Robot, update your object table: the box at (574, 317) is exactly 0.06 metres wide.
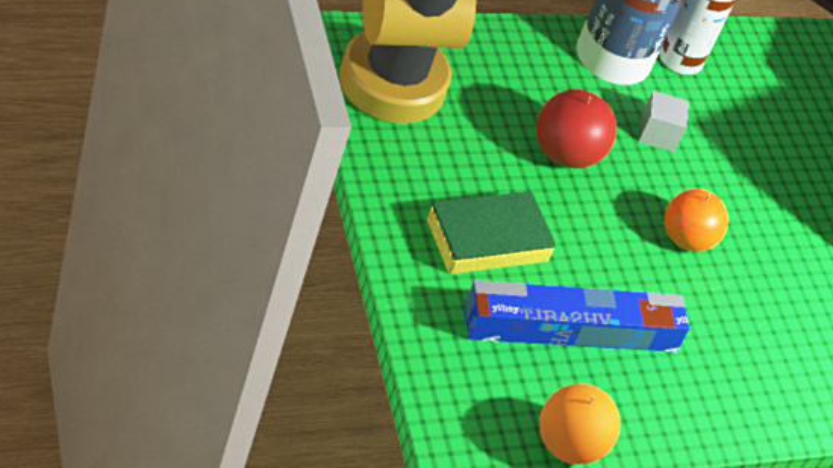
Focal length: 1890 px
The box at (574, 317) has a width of 0.06 metres.
